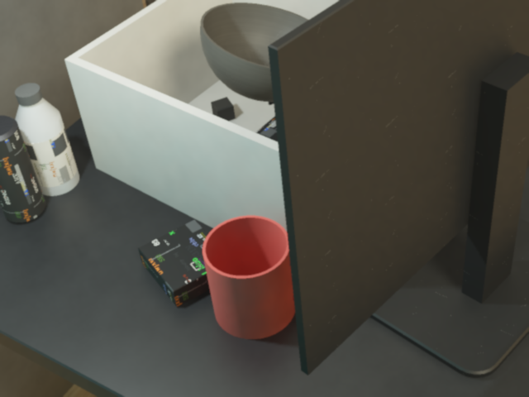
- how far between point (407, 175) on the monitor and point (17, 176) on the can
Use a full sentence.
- Going straight from point (407, 175) on the monitor to point (17, 176) on the can covers 20.4 in.
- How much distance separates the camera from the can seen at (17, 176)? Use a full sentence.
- The distance from the camera to the can seen at (17, 176) is 40 in.
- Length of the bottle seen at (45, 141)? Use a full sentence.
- The overall length of the bottle seen at (45, 141) works out to 5.9 in.
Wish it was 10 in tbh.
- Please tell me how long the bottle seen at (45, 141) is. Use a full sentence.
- The longest visible dimension of the bottle seen at (45, 141) is 5.9 in.
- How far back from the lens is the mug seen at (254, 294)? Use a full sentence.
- Seen from the camera, the mug seen at (254, 294) lies at a depth of 33.4 in.
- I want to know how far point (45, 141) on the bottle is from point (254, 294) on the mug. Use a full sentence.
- The Euclidean distance from point (45, 141) on the bottle to point (254, 294) on the mug measures 14.2 in.
